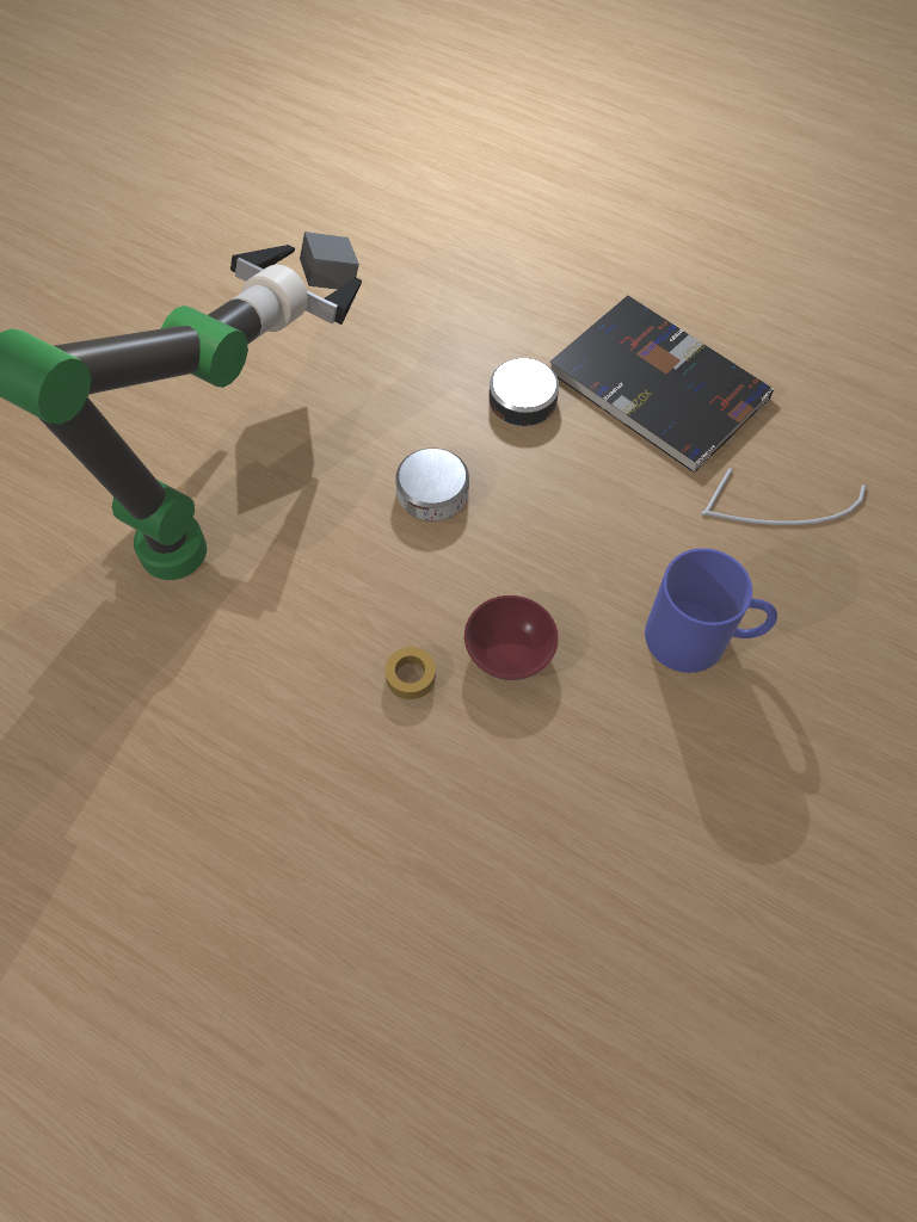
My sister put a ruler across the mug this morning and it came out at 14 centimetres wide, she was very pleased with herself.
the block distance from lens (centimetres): 122.2
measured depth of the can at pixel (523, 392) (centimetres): 133.1
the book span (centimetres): 25.3
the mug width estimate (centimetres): 14
